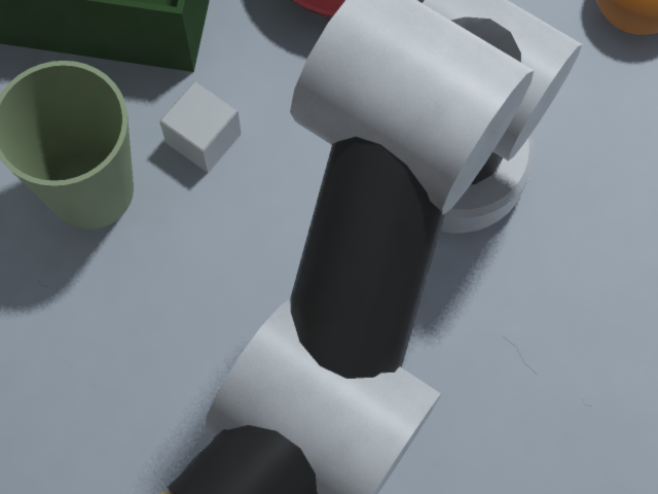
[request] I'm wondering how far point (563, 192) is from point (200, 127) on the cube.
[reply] 0.235 m
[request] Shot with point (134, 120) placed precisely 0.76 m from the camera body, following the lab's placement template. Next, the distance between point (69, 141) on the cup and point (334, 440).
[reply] 0.335 m
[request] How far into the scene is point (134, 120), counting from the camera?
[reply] 0.76 m
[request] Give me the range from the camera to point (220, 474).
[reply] 0.477 m
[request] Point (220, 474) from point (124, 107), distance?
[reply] 0.254 m
